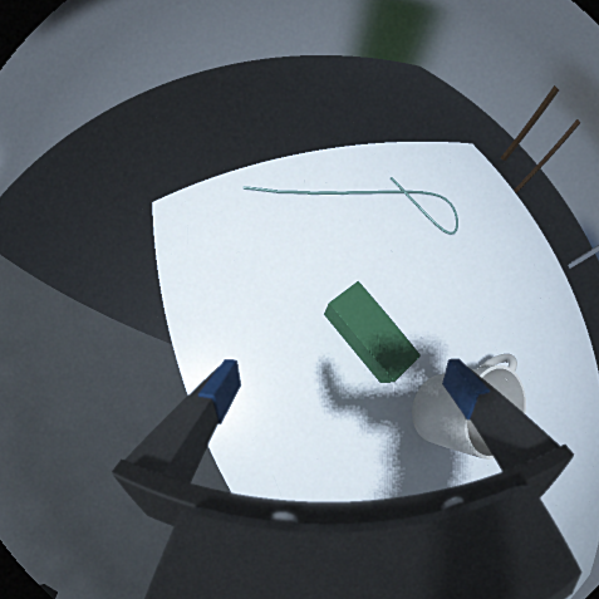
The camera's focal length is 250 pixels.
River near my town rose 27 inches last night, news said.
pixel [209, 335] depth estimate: 10 inches
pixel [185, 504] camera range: 1.4 inches
